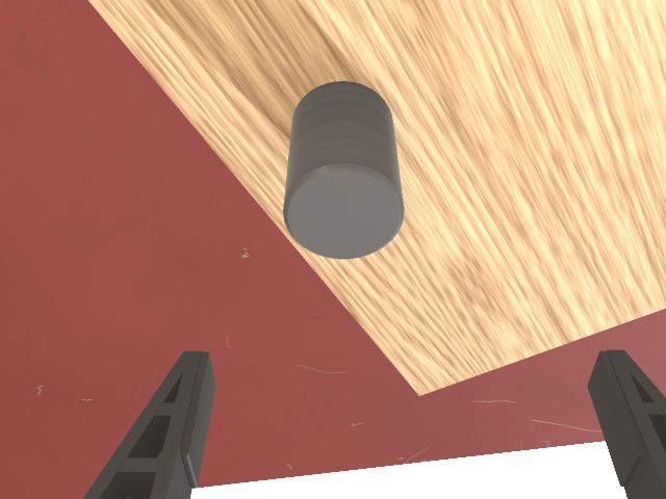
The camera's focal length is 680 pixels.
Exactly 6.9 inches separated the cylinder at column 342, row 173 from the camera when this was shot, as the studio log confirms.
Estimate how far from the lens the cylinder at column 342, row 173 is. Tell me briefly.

The depth is 6.9 inches.

